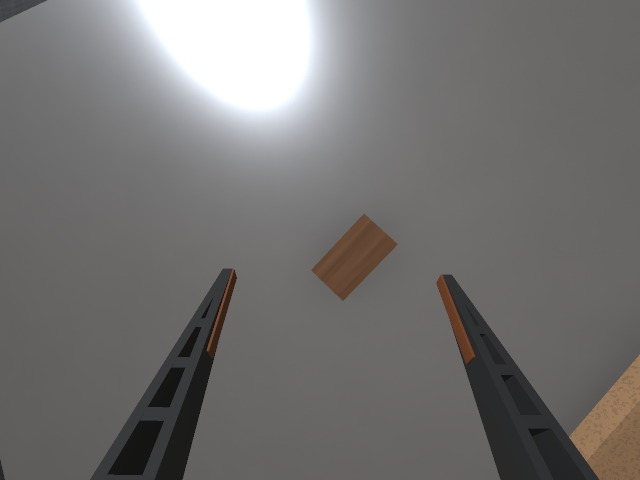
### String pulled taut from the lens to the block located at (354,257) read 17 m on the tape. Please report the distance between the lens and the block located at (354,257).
It looks closer to 16.6 centimeters, so I'd double-check that 17 m.

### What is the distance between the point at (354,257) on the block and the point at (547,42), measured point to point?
The distance is about 17.5 centimeters.

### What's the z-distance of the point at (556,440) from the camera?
The camera is 7.6 centimeters from the point at (556,440).

